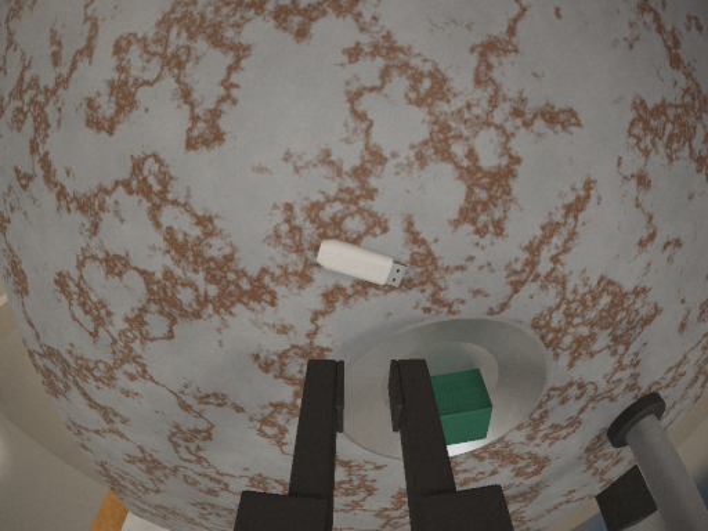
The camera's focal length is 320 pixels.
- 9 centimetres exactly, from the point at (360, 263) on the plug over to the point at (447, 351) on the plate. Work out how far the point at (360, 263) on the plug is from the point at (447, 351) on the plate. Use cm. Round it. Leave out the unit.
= 9
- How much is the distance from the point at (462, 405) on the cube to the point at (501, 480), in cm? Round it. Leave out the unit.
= 24
